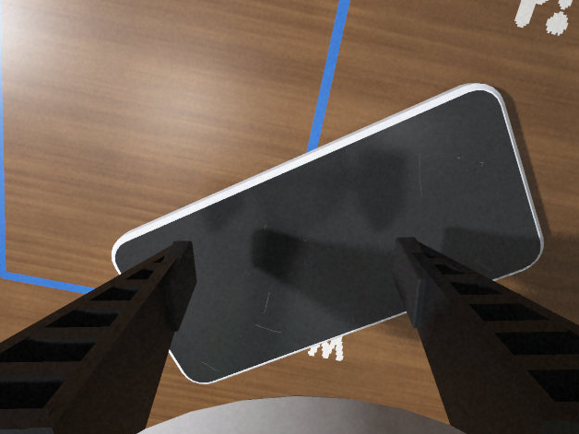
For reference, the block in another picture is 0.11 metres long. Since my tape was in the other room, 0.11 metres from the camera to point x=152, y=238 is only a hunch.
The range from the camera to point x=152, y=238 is 0.155 metres.
